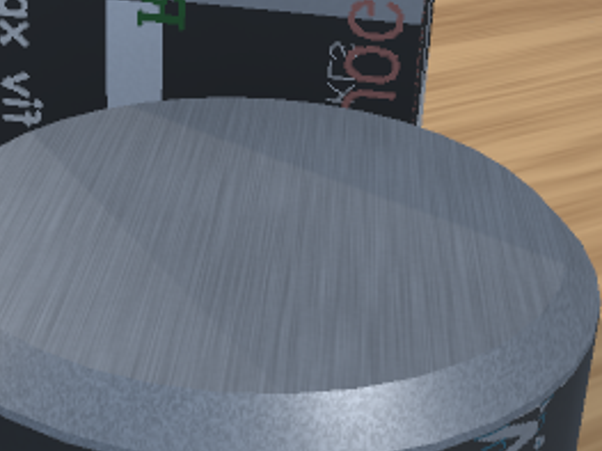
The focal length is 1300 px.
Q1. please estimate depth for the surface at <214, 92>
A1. Approximately 17.9 cm.

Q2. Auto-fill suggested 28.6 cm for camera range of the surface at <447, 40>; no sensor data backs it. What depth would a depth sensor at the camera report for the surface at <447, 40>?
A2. Approximately 52.8 cm.

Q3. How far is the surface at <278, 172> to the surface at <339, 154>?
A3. Approximately 0.9 cm.

